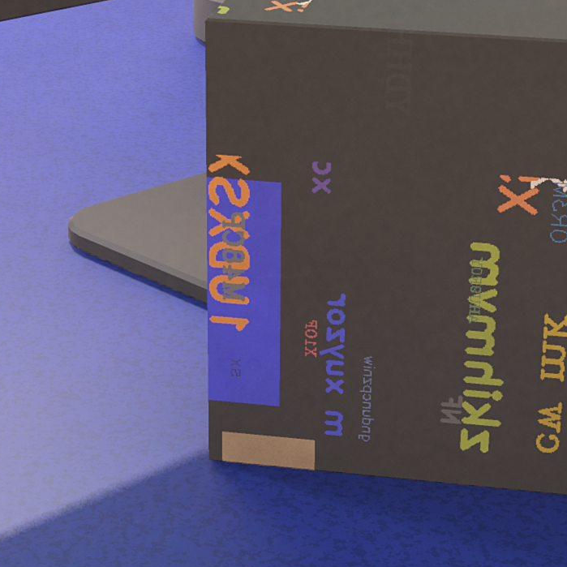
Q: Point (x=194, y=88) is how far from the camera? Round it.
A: About 106 cm
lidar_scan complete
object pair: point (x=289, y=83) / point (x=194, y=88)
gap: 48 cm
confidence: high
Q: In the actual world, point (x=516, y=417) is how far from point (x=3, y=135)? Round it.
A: About 44 cm
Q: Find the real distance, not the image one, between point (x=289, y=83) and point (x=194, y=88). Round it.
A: 48 cm
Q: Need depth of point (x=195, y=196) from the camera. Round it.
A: About 85 cm
